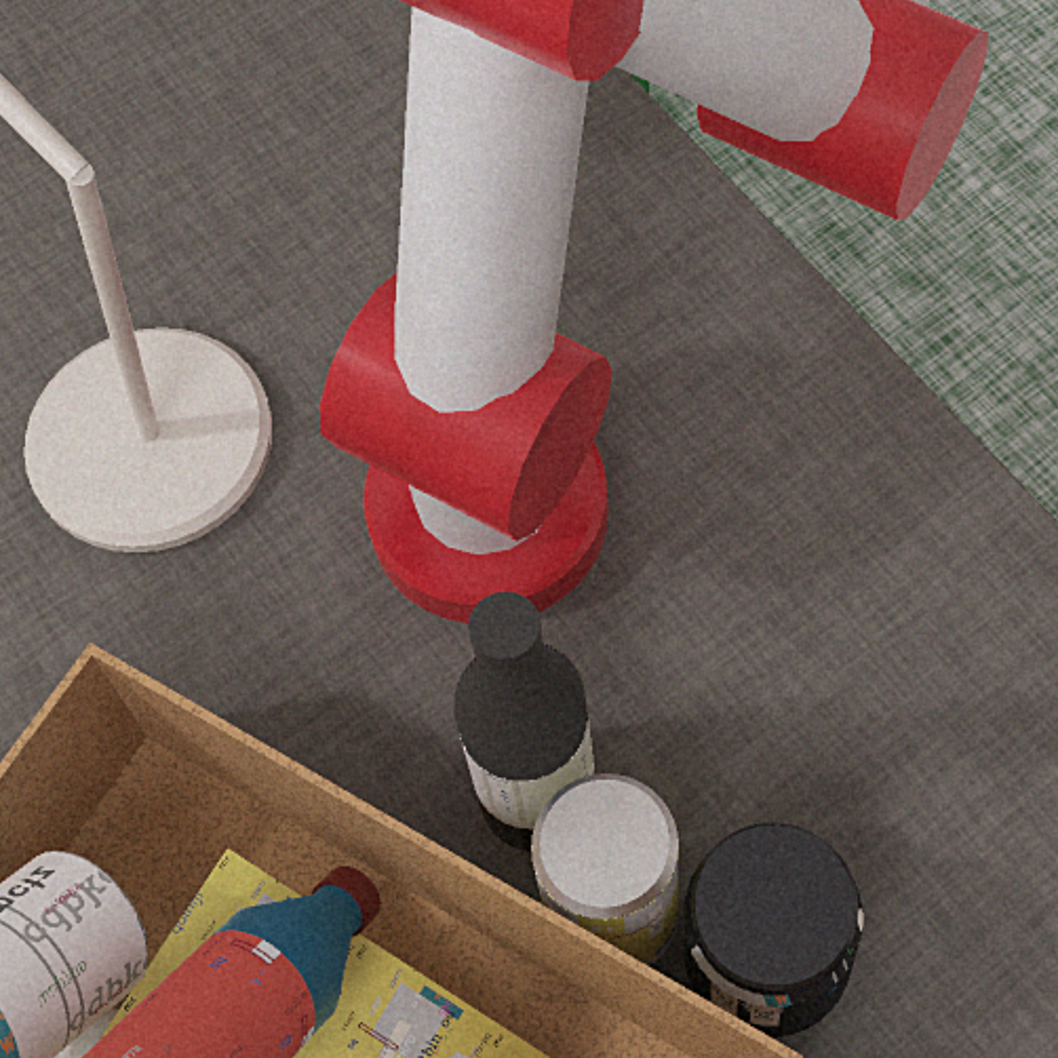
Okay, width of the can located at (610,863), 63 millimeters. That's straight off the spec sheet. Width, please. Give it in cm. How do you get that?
Actual size = 6.3 cm (given)
So the width is 6.3 cm.
